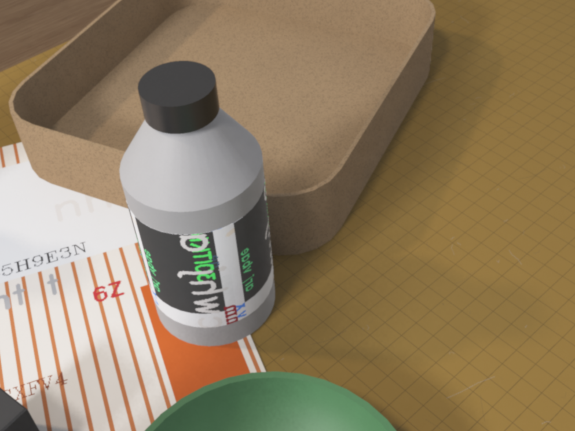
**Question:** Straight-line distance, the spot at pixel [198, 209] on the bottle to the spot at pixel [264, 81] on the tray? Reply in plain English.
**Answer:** The Euclidean distance from the spot at pixel [198, 209] on the bottle to the spot at pixel [264, 81] on the tray measures 22.8 cm.

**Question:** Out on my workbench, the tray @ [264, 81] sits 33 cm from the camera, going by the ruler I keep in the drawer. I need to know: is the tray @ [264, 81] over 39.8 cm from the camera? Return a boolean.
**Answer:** false

